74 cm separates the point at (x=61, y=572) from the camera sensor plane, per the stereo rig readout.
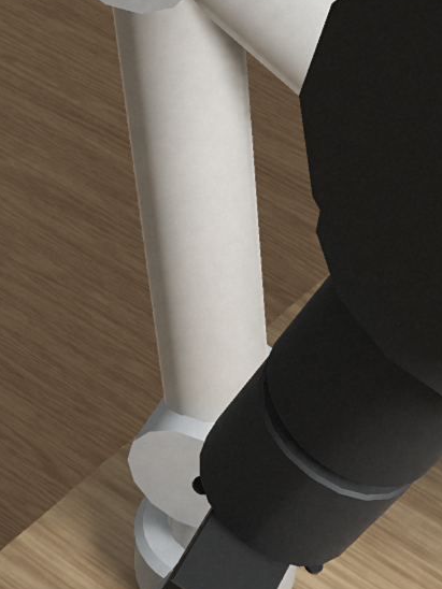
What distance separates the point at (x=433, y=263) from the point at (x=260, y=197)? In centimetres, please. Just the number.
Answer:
170
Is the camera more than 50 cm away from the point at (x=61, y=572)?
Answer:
yes
